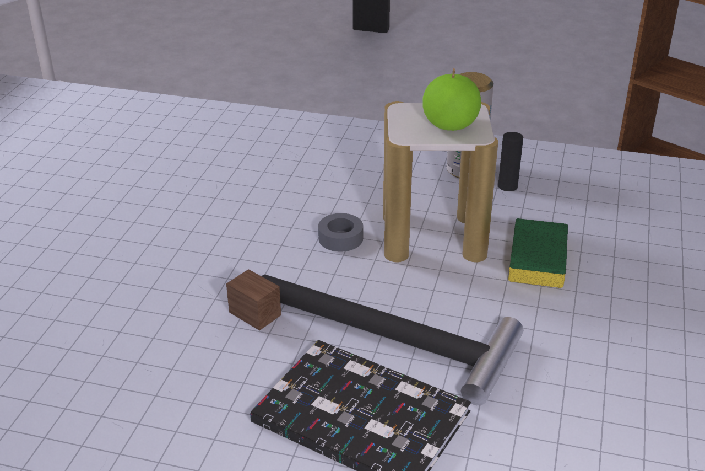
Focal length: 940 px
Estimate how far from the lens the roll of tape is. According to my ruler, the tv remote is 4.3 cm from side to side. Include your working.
Real size ≈ 5.2 cm
Opposite edges: (318, 232), (362, 232)
Apparent size = 362 − 318 = 44 px
Depth = focal length × real size / apparent size = 940 × 5.2 / 44 = 111.1 cm
